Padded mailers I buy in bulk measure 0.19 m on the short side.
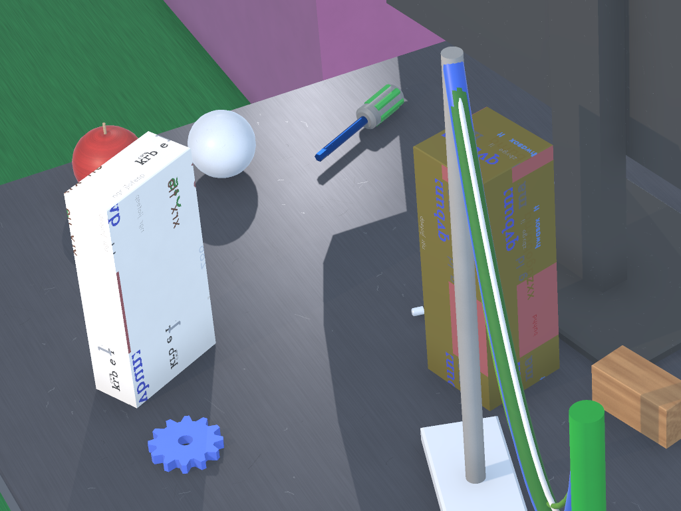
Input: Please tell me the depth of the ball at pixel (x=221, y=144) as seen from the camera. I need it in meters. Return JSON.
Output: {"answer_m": 2.21}
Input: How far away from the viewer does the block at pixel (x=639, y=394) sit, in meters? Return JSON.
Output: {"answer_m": 1.93}
